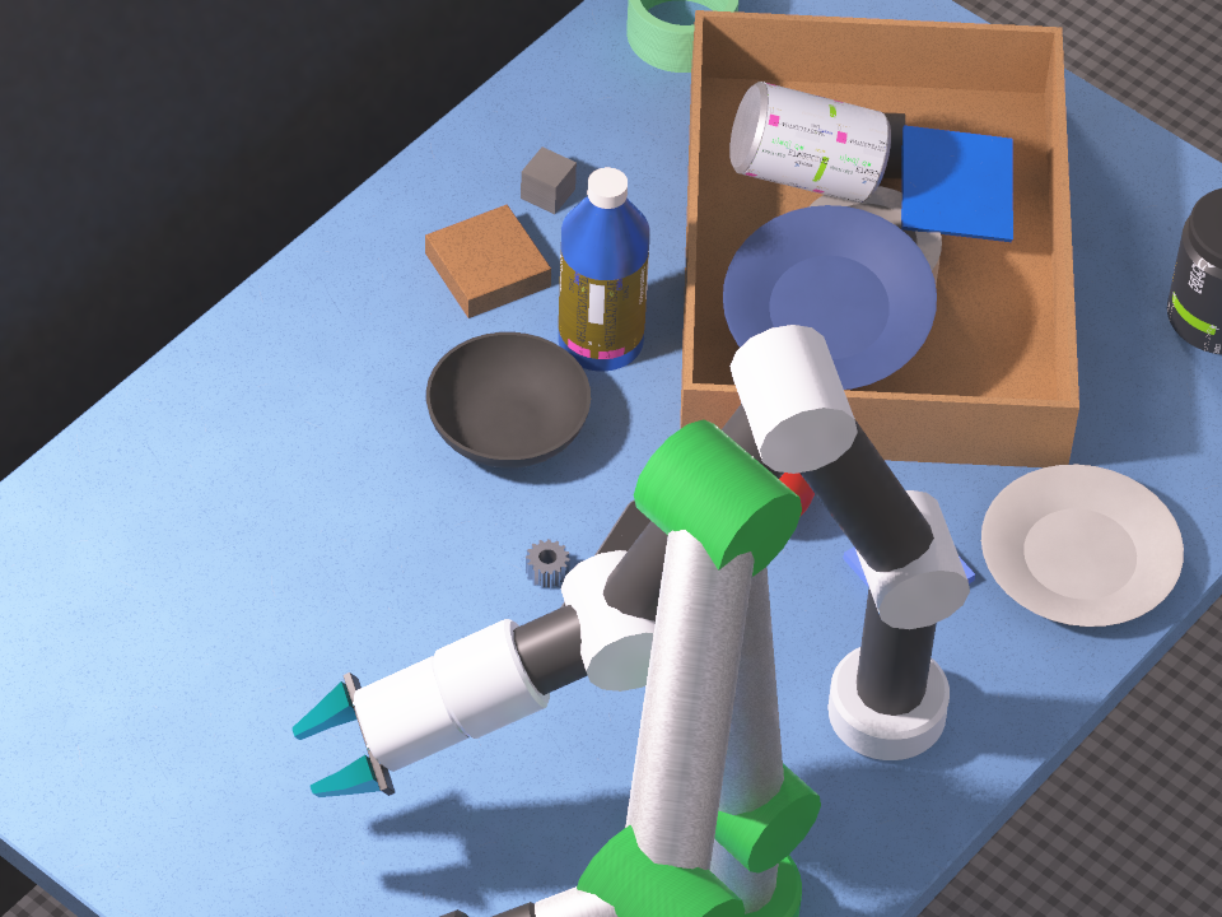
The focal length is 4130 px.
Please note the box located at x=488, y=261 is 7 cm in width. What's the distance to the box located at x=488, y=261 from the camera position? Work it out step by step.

True size = 7.0 cm (your figure)
Edge pixels: (442, 278), (533, 243)
Size in the image = √((533 - 442)² + (278 - 243)²) = 97 px
Depth = focal length × true size / size in the image = 4130 × 7.0 / 97 = 298.0 cm
